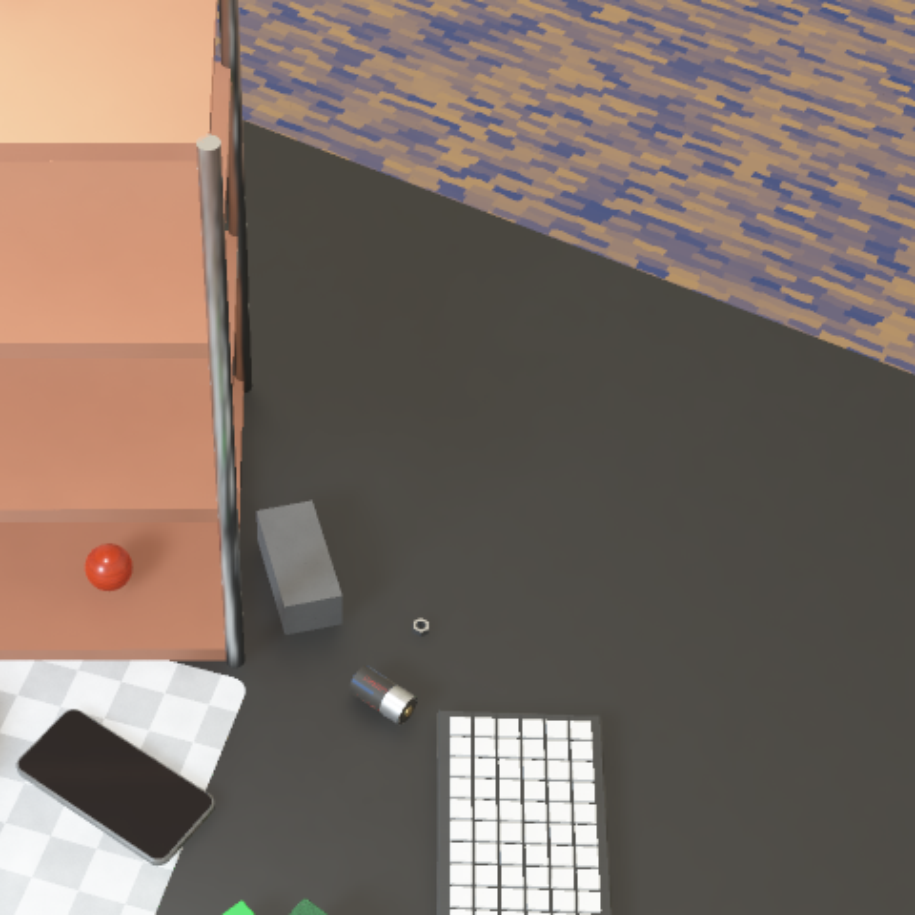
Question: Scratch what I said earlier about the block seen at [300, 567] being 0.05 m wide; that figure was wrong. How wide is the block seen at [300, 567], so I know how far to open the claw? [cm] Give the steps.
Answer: Distance from the camera ~ 173.3 cm
Opposite edges: (270, 576), (330, 558)
Span in pixels = sqrt((330 - 270)**2 + (576 - 558)**2) = 63 px
Focal length ~ 2090 px
Physical span = distance from the camera * span in pixels / focal length = 173.3 * 63 / 2090 = 5.2 cm
